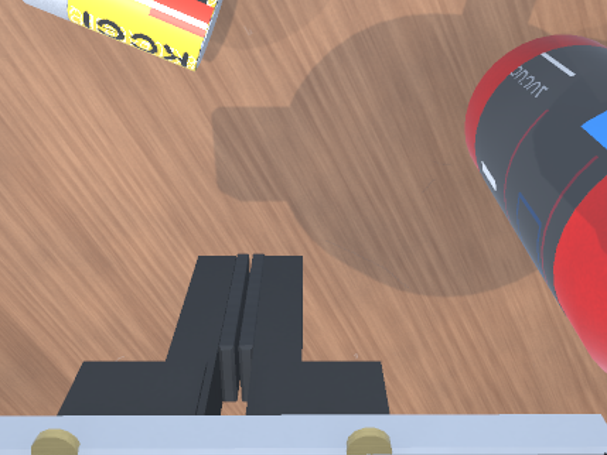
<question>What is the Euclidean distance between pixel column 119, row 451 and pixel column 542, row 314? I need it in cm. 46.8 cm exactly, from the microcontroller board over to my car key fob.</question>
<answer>The direct distance between pixel column 119, row 451 and pixel column 542, row 314 works out to 21.6 cm.</answer>
